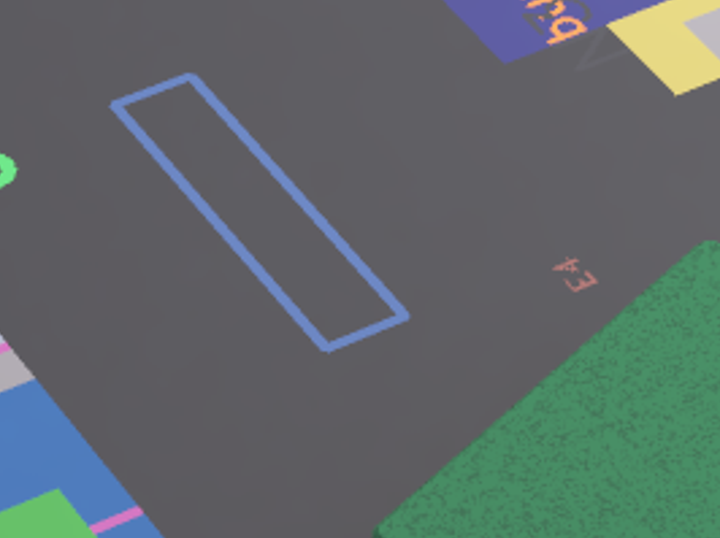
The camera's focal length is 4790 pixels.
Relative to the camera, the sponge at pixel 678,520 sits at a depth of 76.8 centimetres.
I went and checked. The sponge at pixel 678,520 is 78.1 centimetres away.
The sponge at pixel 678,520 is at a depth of 78.1 centimetres.
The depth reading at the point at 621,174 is 88.1 centimetres.
